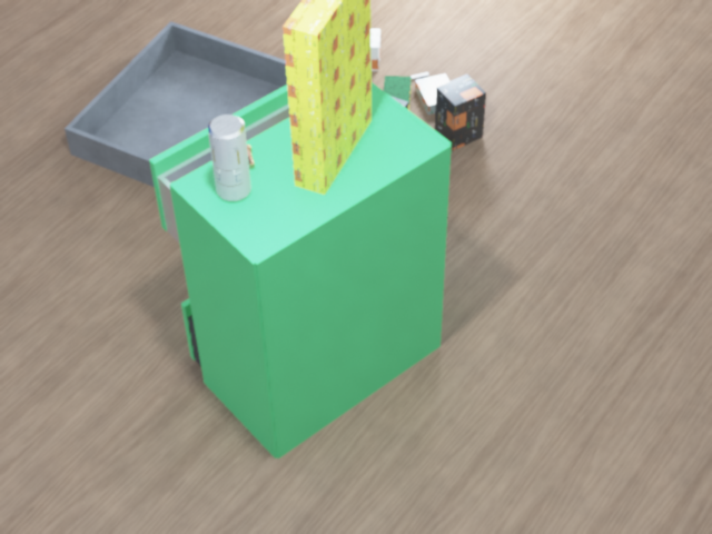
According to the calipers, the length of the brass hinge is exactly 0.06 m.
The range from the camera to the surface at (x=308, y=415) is 2.23 m.
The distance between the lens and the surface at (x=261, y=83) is 2.9 m.
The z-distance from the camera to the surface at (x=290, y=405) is 2.17 m.
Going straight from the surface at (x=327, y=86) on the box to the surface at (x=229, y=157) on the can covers 0.18 m.
